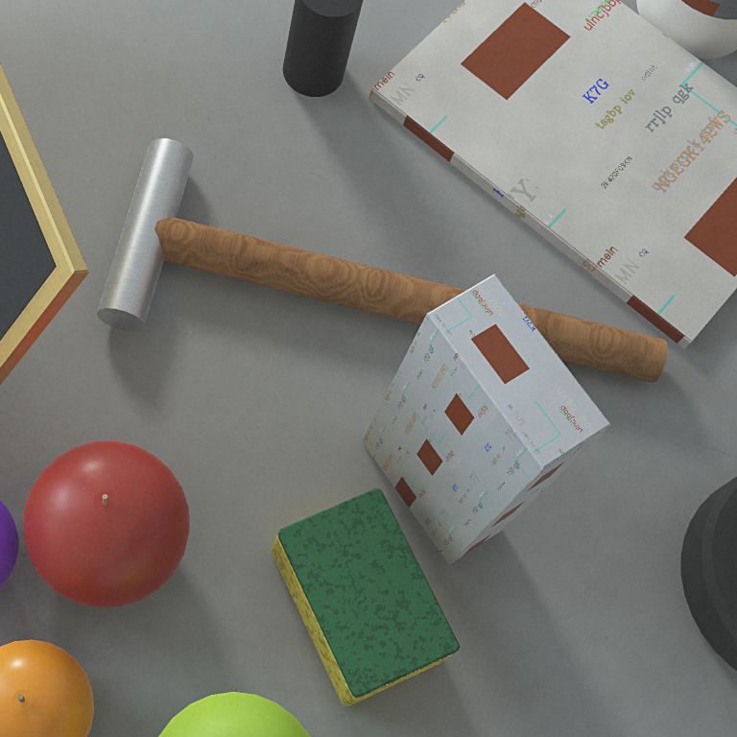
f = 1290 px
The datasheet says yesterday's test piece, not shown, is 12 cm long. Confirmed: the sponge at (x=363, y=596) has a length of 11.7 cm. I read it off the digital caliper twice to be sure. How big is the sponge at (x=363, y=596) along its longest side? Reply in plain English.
Using the given value, 11.7 cm.
